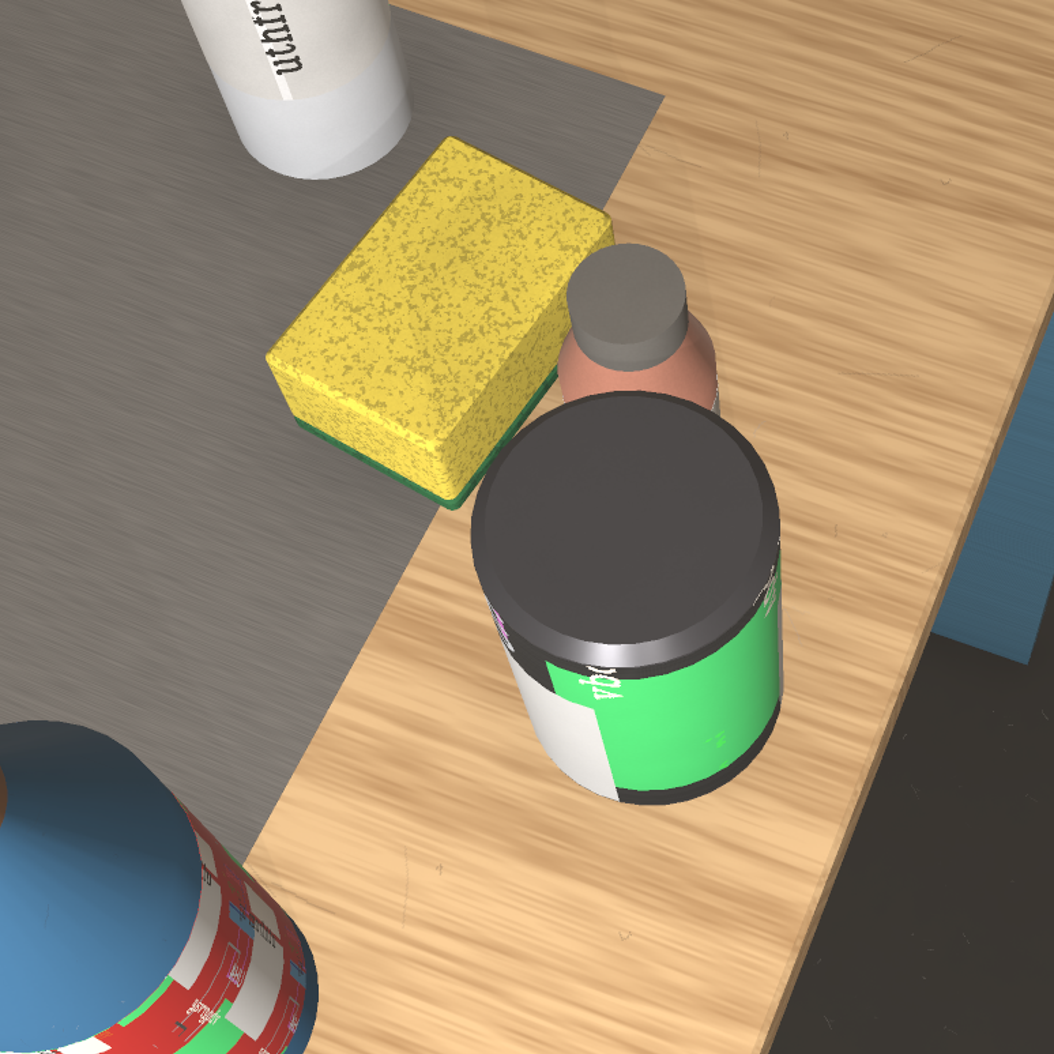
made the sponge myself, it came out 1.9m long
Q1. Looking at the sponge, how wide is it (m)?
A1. 0.07m

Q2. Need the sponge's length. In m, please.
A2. Roughly 0.101m. The 1.9m figure must have the wrong number or unit.

